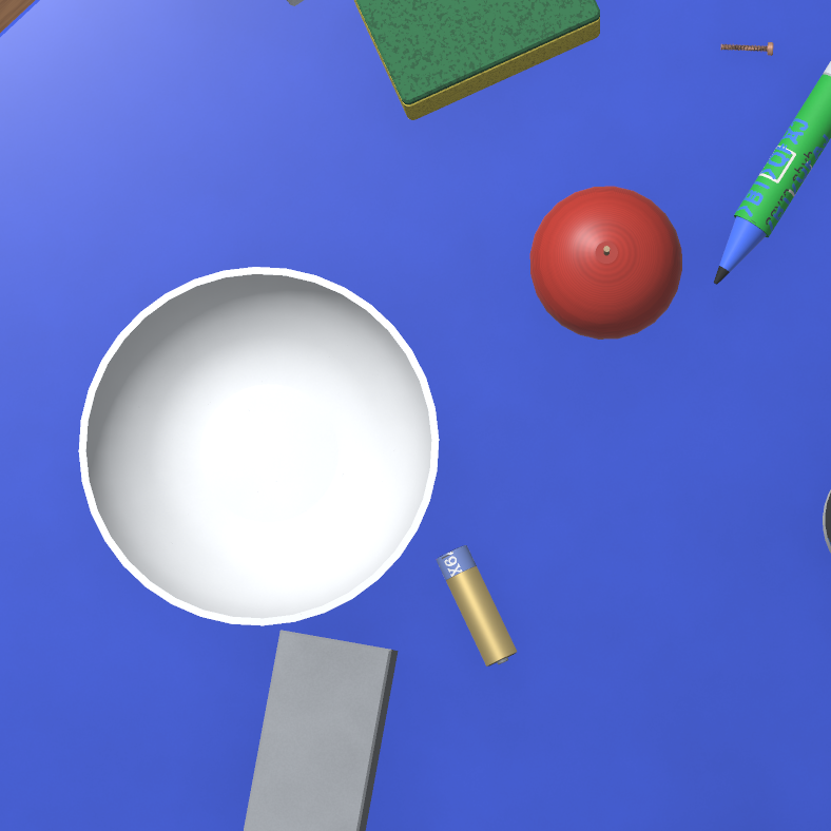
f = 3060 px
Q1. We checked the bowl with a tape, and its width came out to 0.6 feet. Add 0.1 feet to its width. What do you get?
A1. 0.7 feet.

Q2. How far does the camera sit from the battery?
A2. Approximately 5.2 feet.

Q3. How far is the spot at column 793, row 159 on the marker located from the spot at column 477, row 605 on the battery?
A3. Approximately 0.9 feet.

